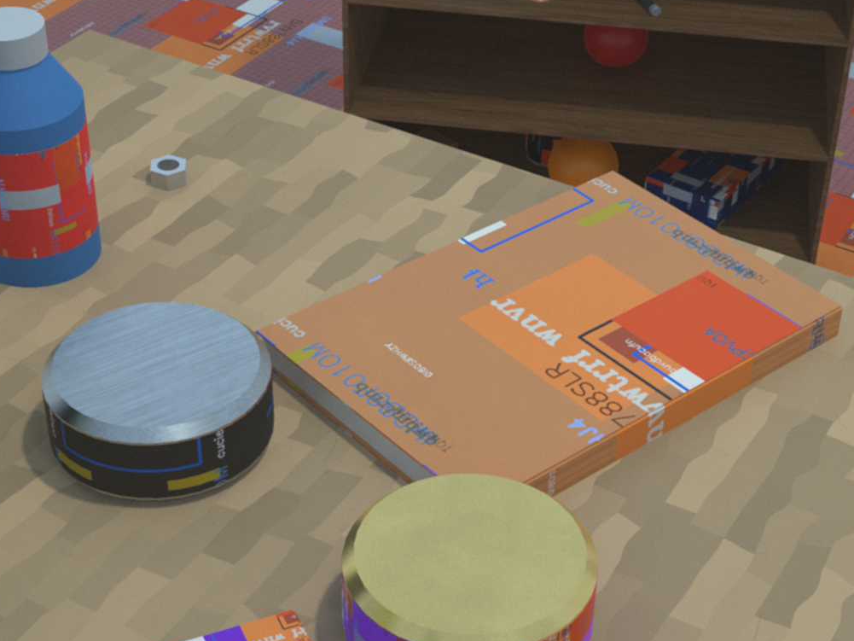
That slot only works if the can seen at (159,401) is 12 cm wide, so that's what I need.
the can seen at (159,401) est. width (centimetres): 8
